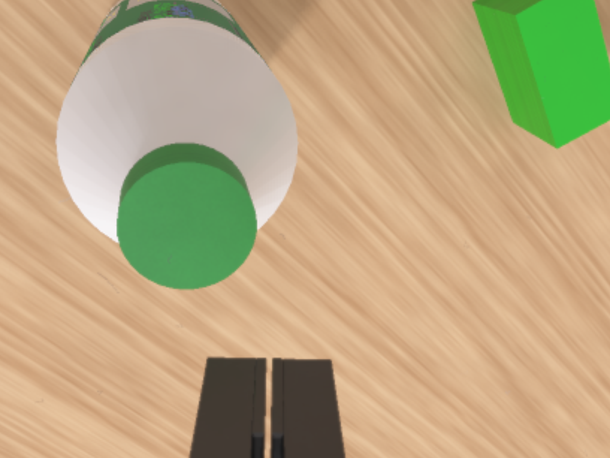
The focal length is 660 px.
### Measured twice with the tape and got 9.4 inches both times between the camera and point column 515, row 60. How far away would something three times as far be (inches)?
28.2 inches

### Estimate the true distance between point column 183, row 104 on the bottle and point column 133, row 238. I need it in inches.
about 1.2 inches

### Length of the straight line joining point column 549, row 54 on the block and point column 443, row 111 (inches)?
about 1.9 inches

